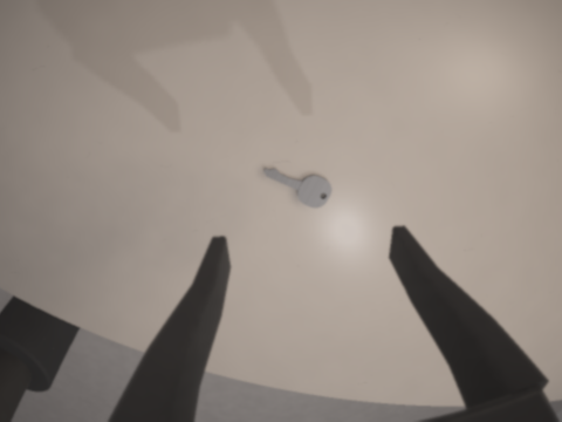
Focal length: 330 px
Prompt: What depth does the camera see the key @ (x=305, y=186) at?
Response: Around 19.6 centimetres.

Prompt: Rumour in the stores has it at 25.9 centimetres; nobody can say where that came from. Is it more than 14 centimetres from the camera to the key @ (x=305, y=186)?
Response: Yes.

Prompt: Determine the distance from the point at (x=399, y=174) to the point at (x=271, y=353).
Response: Around 17.6 centimetres.

